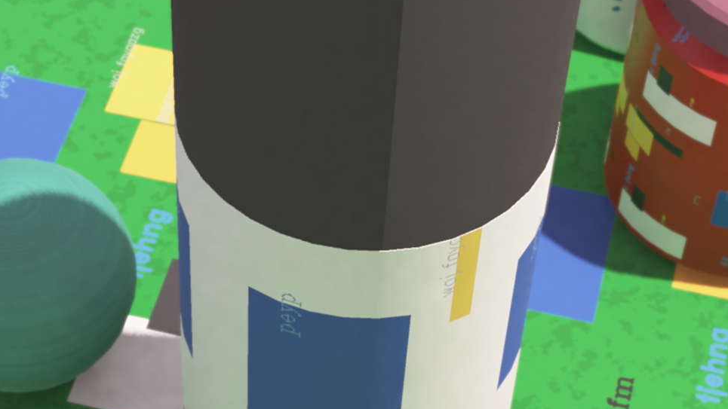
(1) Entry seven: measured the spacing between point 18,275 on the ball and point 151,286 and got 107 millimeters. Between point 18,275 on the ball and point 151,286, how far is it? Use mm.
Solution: 107 millimeters.
